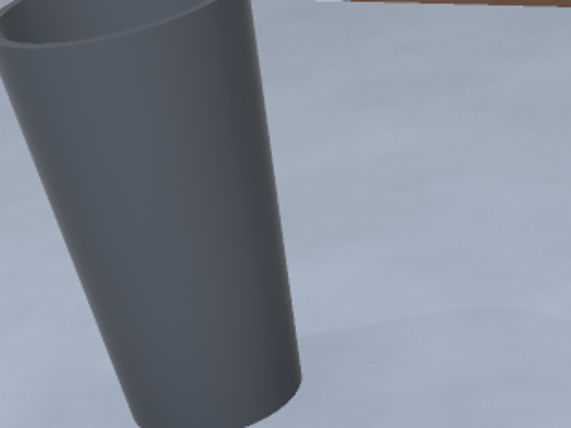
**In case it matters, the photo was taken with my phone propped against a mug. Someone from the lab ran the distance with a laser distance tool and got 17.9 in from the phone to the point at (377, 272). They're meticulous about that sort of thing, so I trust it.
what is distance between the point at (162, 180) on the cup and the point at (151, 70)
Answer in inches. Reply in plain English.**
Taking depth into account, the point at (162, 180) on the cup and the point at (151, 70) are 0.9 in apart.

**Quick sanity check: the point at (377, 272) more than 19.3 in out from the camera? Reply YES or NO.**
NO

